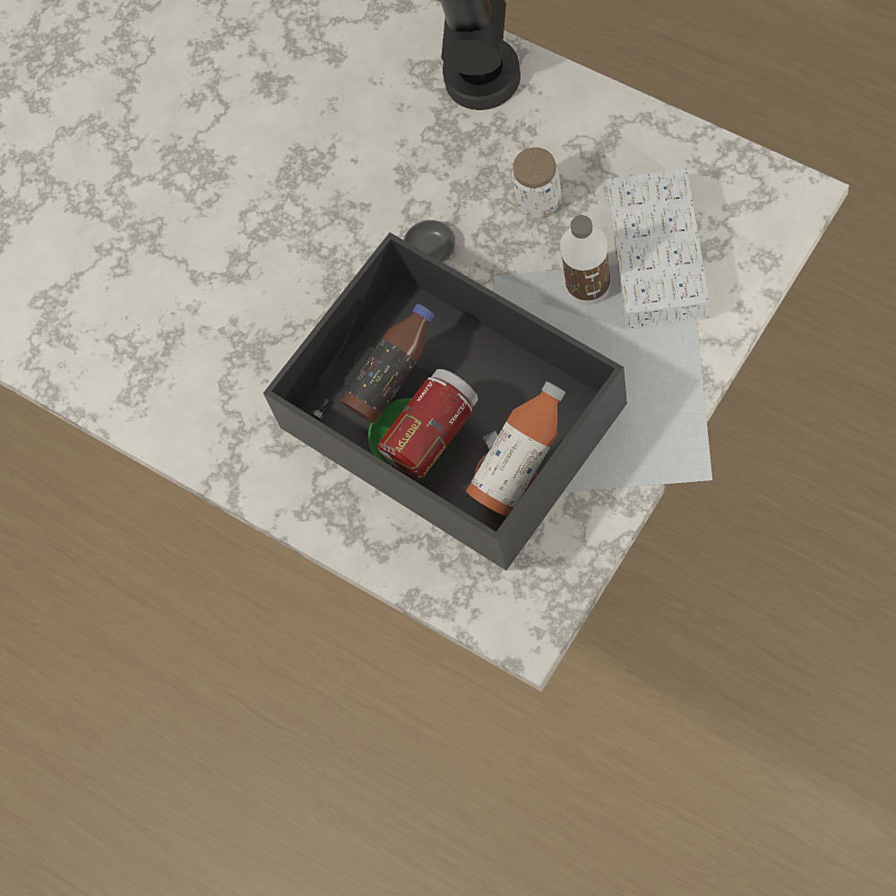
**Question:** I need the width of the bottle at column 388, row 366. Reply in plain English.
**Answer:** The bottle at column 388, row 366 measures 6 centimetres across.

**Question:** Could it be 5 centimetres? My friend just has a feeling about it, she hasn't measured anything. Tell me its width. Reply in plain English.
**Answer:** For the bottle at column 388, row 366, the width is 6 centimetres.

